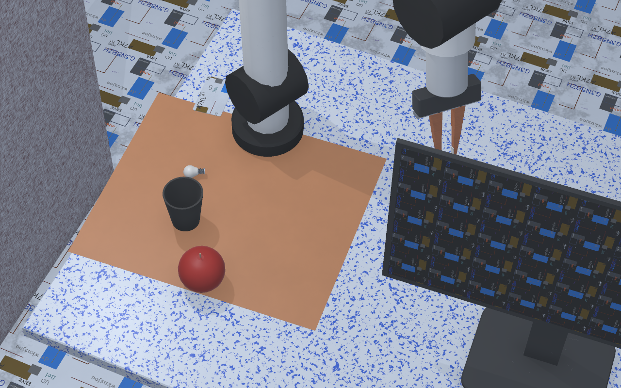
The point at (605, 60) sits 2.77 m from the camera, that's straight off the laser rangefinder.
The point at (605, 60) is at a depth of 2.77 m.
